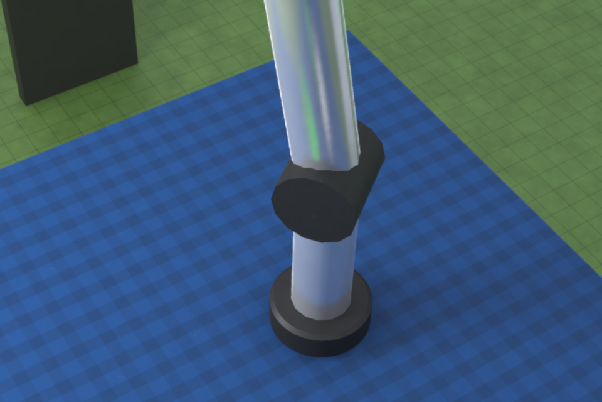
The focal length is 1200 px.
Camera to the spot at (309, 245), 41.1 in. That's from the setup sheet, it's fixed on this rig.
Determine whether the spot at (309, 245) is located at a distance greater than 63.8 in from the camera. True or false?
false
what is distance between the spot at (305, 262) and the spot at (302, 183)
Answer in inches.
4.6 in
